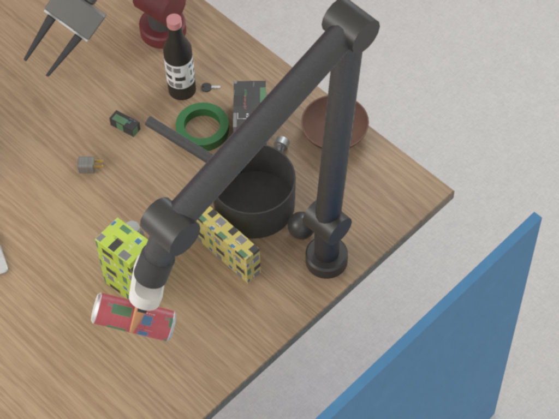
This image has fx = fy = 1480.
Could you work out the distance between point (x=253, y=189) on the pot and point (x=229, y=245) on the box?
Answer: 0.7 ft
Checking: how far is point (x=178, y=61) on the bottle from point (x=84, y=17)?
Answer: 0.8 ft
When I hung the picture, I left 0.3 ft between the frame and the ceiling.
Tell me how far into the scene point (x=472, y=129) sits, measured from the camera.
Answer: 13.4 ft
